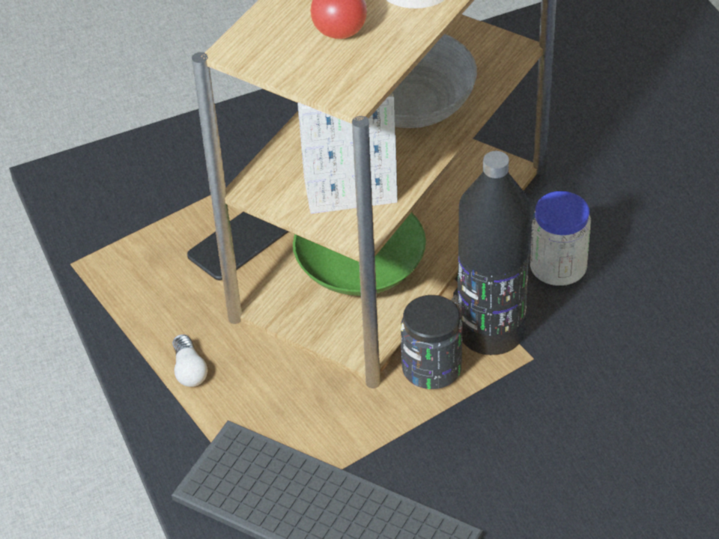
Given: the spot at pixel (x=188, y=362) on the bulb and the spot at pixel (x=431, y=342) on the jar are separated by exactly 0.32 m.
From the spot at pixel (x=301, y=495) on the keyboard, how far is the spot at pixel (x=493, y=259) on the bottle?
I get 0.38 m.

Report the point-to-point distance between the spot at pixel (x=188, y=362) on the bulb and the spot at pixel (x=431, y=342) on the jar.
Using the given value, 0.32 m.

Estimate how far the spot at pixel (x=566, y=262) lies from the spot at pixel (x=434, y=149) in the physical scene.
It comes to 0.26 m.

